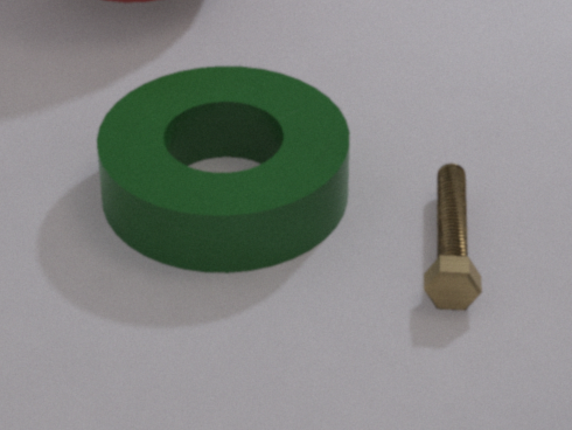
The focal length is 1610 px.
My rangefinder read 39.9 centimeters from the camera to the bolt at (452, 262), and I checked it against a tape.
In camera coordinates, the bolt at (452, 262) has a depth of 39.9 centimeters.
